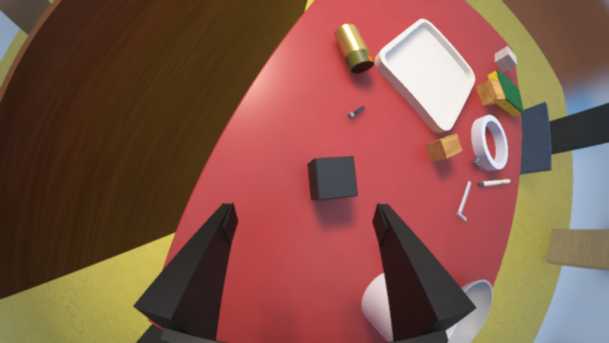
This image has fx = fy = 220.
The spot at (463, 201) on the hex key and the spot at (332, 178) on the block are 228 mm apart.
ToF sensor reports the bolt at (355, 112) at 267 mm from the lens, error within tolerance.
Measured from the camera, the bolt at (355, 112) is 267 mm away.
